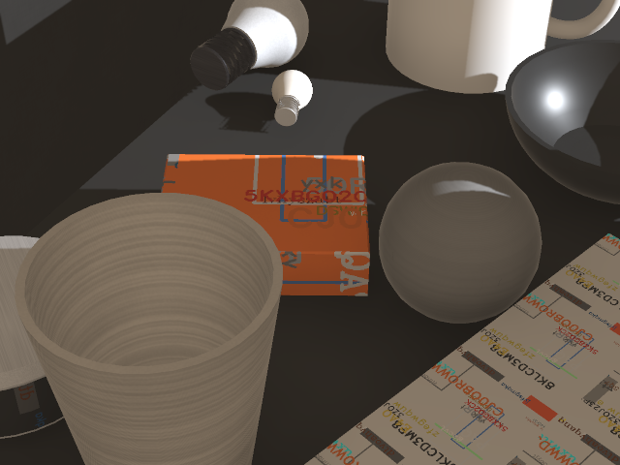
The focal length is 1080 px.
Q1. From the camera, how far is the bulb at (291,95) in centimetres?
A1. 56 centimetres

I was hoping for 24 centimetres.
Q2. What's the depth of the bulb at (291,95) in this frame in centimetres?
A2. 56 centimetres

